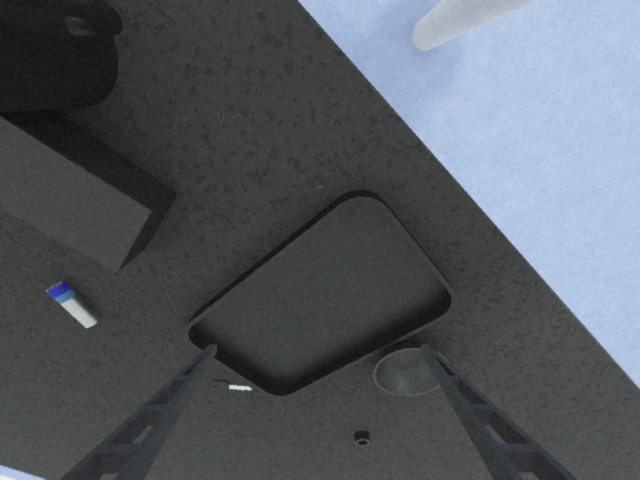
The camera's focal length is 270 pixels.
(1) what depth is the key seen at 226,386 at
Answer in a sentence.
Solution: The z-distance from the camera to the key seen at 226,386 is 32 cm.
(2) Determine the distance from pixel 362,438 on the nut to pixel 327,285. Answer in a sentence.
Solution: The distance from pixel 362,438 on the nut to pixel 327,285 is 25.5 cm.
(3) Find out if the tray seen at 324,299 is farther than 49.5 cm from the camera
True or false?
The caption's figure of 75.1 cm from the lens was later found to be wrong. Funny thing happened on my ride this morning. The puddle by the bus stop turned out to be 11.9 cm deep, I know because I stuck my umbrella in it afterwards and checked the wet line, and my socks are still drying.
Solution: False
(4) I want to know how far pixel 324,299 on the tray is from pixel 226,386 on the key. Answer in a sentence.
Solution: Between pixel 324,299 on the tray and pixel 226,386 on the key, the distance is 18.2 cm.
